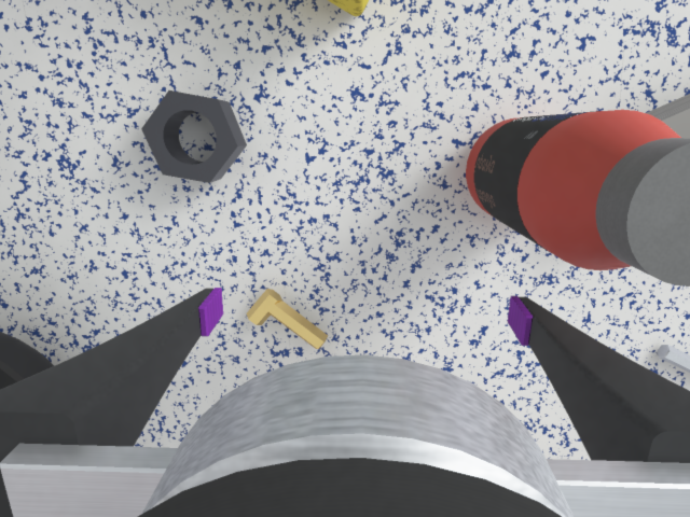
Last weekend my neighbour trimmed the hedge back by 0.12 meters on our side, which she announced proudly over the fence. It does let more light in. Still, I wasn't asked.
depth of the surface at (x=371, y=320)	0.224 meters
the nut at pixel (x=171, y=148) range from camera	0.194 meters
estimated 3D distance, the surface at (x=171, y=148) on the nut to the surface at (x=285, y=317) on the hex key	0.085 meters
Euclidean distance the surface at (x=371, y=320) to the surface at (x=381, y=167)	0.071 meters
